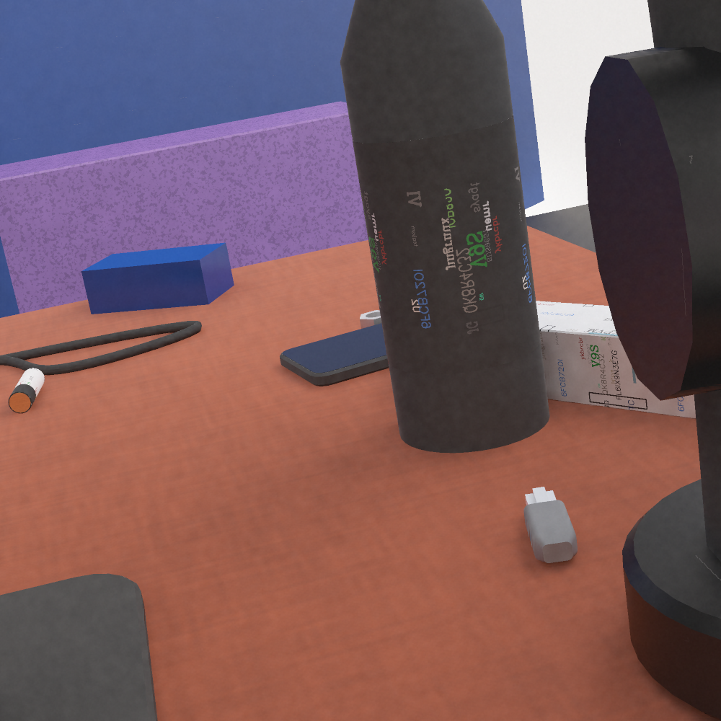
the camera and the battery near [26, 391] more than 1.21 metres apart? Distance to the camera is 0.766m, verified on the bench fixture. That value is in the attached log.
No.
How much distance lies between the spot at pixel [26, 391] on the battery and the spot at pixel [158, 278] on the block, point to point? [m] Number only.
0.221
